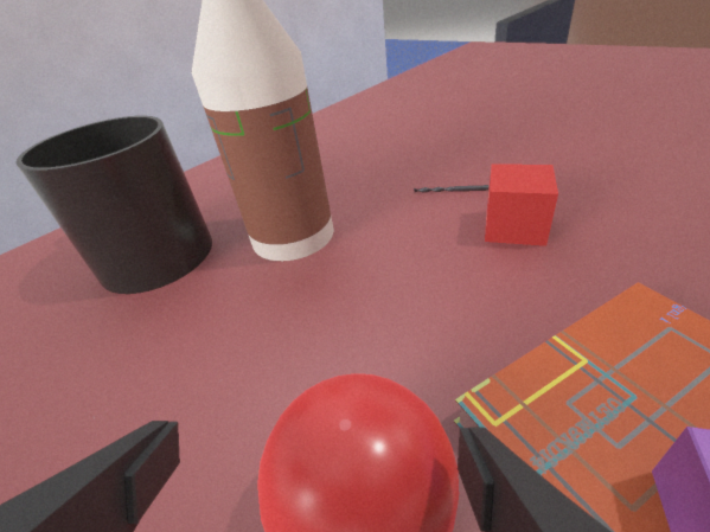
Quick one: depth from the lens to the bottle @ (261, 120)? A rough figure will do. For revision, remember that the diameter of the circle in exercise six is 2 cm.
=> 23 cm, roughly.
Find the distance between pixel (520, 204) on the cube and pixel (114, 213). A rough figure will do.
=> Roughly 26 cm.
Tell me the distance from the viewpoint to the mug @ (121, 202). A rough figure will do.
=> Roughly 24 cm from the viewpoint.
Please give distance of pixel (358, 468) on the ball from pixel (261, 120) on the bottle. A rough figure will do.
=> Somewhere around 19 cm.
